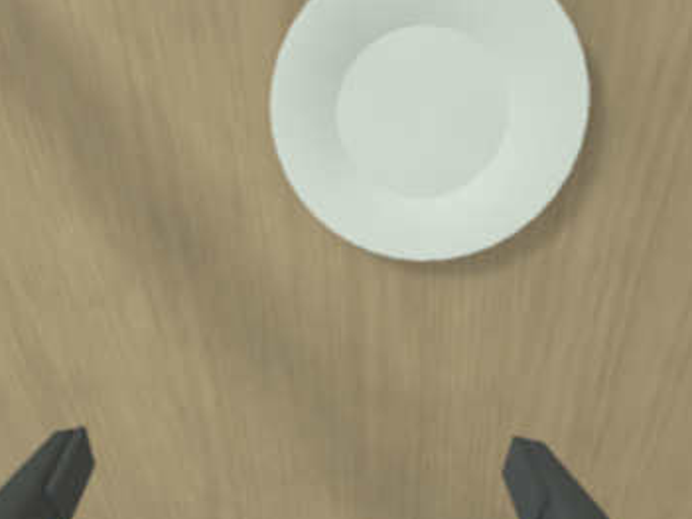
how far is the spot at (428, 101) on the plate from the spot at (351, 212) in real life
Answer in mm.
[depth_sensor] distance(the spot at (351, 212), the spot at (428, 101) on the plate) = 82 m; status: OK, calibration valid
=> About 82 mm, going by the photo. Is 82 m a typo?
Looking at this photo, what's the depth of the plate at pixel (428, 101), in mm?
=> 318 mm
